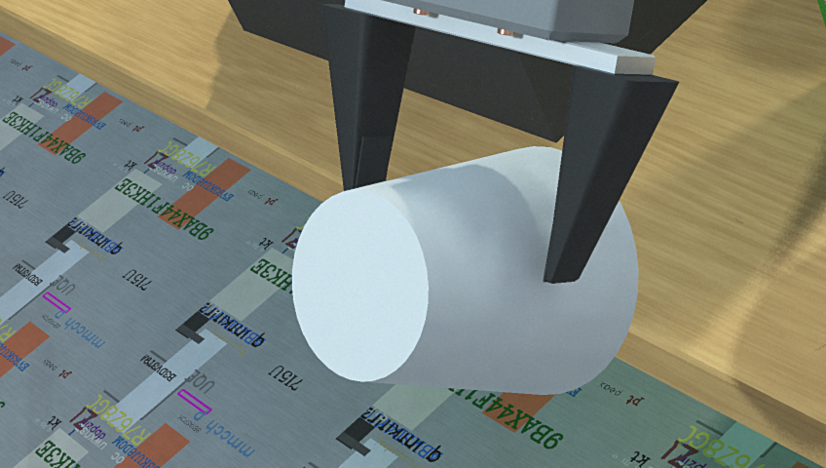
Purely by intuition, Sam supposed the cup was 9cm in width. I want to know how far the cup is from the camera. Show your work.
True span ≈ 7.0 cm
Edge pixels: (439, 169), (492, 390)
Span in pixels = √((492 − 439)² + (390 − 169)²) = 227 px
Focal length ≈ 2010 px
Depth = focal length × true span / span in pixels = 2010 × 7.0 / 227 = 62.0 cm
